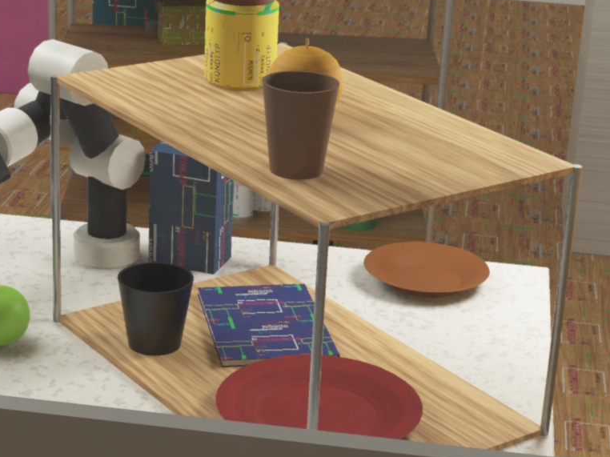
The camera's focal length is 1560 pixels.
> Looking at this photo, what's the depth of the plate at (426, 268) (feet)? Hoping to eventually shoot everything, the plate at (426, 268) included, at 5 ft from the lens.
around 6.5 ft
